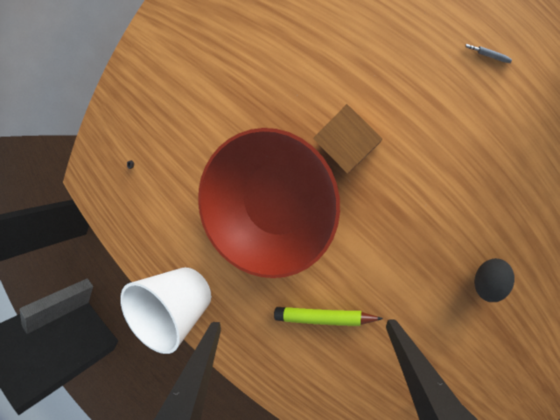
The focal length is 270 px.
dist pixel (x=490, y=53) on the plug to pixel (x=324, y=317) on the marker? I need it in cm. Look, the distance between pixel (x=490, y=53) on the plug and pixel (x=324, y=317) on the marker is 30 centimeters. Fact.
30 centimeters
